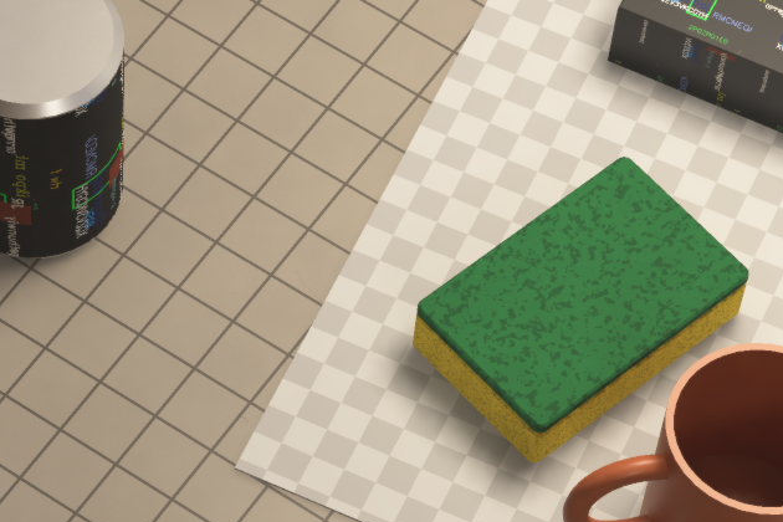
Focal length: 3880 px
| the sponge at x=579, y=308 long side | 0.12 m |
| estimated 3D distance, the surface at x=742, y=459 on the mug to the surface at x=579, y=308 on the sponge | 0.09 m |
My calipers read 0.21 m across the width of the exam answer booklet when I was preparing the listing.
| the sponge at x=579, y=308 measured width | 0.08 m |
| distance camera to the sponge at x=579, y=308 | 1.54 m |
